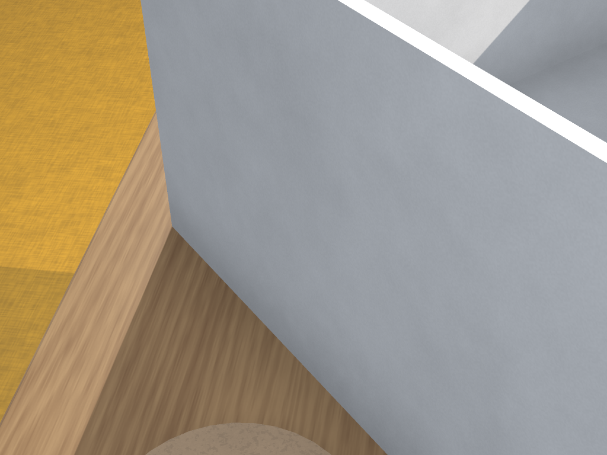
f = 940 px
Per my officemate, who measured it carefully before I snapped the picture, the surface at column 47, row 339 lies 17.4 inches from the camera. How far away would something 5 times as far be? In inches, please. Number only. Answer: 87
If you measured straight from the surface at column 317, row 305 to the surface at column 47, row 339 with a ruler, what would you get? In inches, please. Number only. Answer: 5.4
